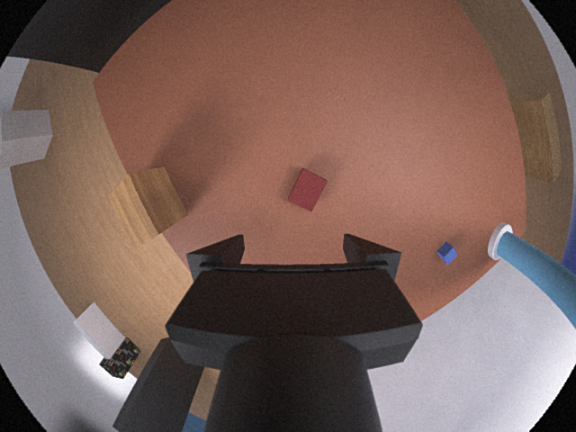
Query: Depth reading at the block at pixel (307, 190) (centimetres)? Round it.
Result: 25 cm
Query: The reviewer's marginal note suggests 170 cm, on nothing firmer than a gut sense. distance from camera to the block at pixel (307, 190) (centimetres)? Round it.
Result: 25 cm
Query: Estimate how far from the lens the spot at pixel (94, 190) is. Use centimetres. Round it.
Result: 107 cm
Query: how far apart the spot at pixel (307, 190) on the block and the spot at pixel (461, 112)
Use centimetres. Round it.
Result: 31 cm
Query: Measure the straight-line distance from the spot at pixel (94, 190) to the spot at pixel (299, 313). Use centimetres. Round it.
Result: 187 cm
